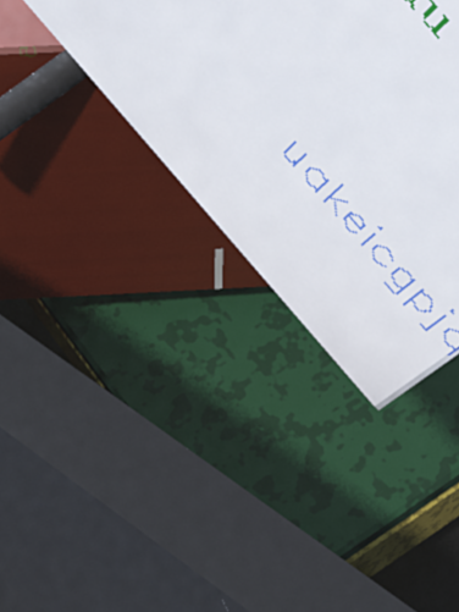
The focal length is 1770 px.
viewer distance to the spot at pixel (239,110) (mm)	211
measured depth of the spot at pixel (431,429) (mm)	344
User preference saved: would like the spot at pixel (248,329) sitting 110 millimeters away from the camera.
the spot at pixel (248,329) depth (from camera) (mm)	358
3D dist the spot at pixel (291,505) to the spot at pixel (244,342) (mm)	37
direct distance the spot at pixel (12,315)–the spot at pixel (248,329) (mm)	83
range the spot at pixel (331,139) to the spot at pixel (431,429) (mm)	149
